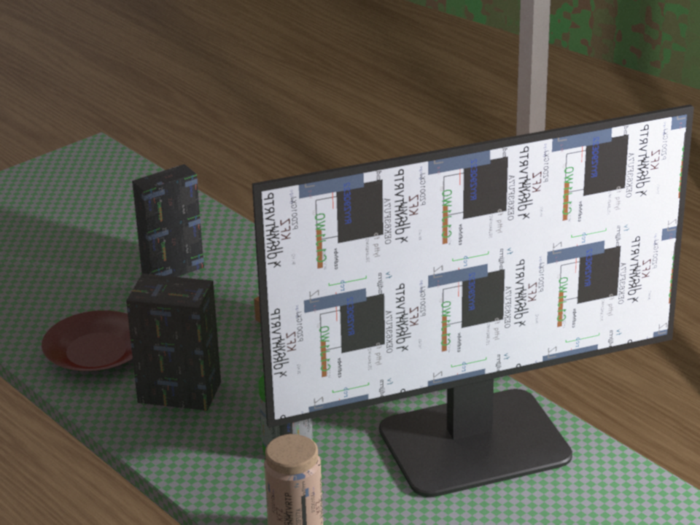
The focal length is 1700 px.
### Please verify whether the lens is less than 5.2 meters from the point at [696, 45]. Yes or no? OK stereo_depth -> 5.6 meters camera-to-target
No

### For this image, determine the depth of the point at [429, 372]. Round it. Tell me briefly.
Depth: 2.4 meters.

